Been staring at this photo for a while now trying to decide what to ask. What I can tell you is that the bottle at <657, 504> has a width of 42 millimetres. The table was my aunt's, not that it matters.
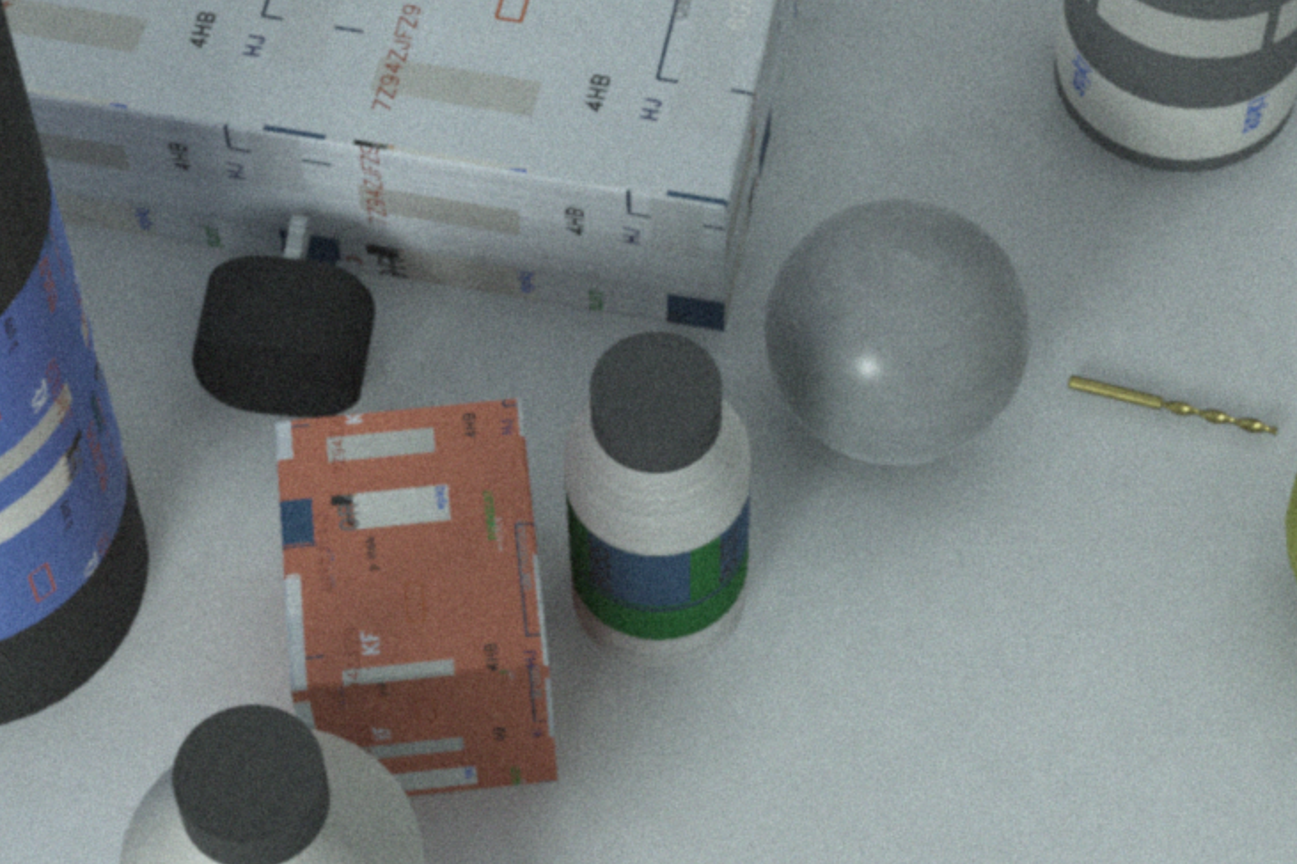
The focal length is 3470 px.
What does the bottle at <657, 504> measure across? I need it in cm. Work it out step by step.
Real span = 4.2 cm, as given
So the width is 4.2 cm.
